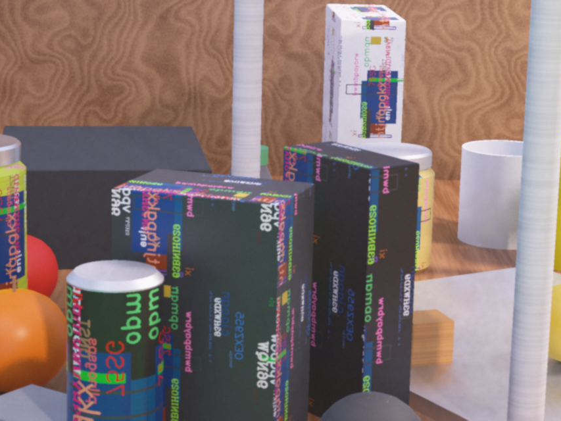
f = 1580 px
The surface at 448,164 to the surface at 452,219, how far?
8 inches

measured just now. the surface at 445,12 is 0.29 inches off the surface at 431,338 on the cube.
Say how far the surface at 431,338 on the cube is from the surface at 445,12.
Roughly 29 inches. The 0.29 inches figure must have the wrong number or unit.

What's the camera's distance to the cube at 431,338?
43.4 inches

